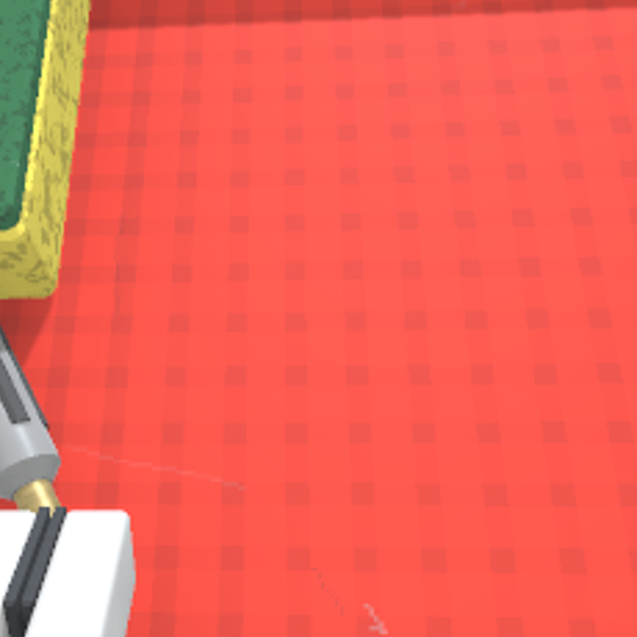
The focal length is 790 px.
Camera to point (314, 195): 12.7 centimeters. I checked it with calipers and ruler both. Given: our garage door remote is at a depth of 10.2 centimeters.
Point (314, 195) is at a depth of 12.7 centimeters.
